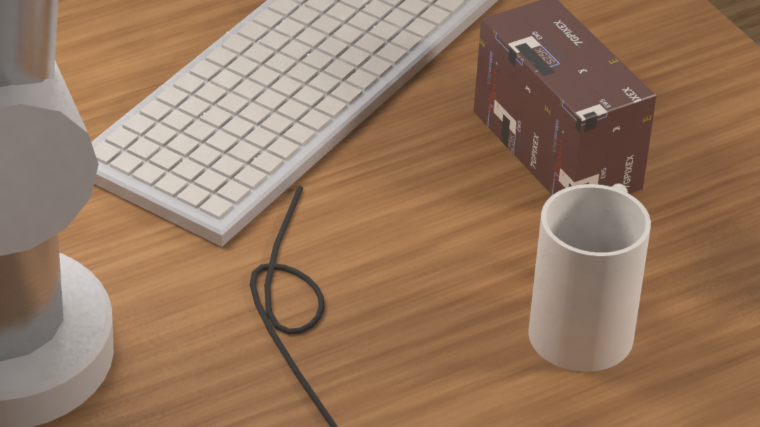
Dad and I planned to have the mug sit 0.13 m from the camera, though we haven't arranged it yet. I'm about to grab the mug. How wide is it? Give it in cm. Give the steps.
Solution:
Depth ≈ 153.9 cm
Edges: (535, 270), (642, 282)
Size in pixels = √((642 − 535)² + (282 − 270)²) = 108 px
Focal length ≈ 2490 px
Real size = depth × size in pixels ÷ focal length = 153.9 × 108 ÷ 2490 = 6.7 cm
